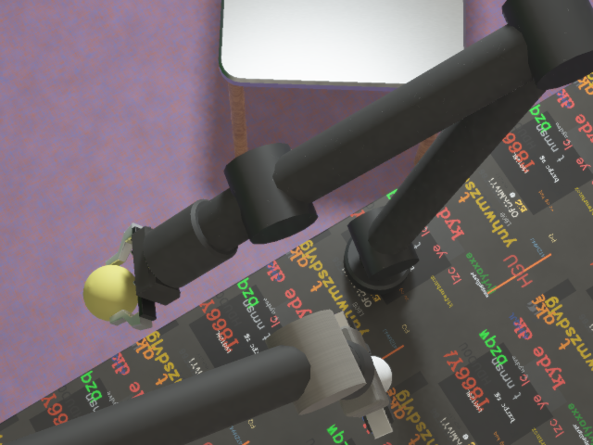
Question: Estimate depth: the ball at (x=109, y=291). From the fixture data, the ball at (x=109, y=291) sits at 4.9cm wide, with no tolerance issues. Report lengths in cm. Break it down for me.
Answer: True size ≈ 4.9 cm (from the question)
Endpoints: (84, 296), (135, 289)
Size in the image = sqrt((135 - 84)^2 + (296 - 289)^2) = 51 px
Focal length ≈ 1210 px
Depth = focal length * true size / size in the image = 1210 * 4.9 / 51 = 116.3 cm
